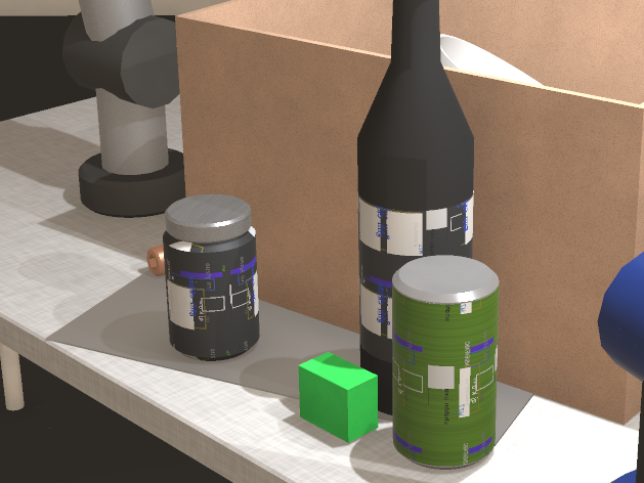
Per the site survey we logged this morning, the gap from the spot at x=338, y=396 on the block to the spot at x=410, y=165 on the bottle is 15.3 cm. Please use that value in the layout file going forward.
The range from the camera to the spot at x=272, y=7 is 112.8 cm.
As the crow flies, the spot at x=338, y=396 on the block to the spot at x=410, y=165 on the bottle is 15.3 cm.
